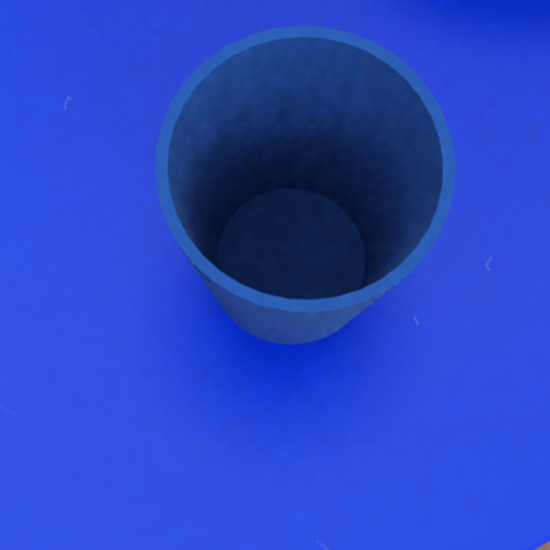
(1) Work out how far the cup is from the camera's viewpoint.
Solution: Maybe 43.9 centimetres.
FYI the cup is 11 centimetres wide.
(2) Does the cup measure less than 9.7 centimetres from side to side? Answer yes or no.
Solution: no
